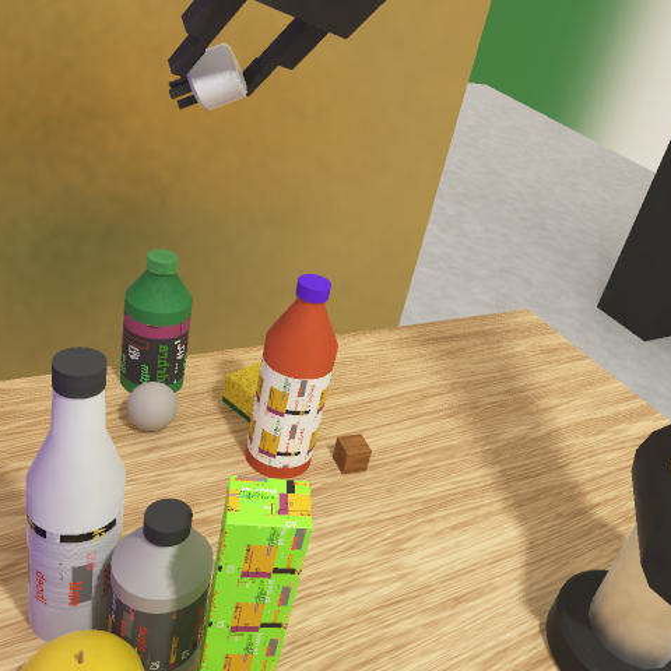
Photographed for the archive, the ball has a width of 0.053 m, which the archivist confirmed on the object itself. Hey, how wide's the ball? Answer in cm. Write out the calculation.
Physical size = 5.3 cm, as given
There's nothing to calculate: the width is 5.3 cm.
